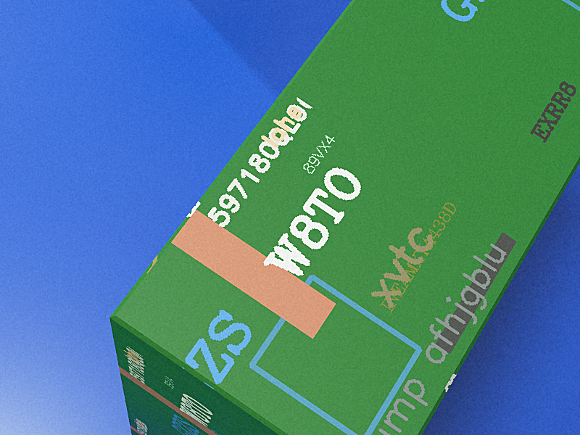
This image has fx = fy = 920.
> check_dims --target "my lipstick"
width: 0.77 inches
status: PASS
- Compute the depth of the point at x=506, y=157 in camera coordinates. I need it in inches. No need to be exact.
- 7 inches
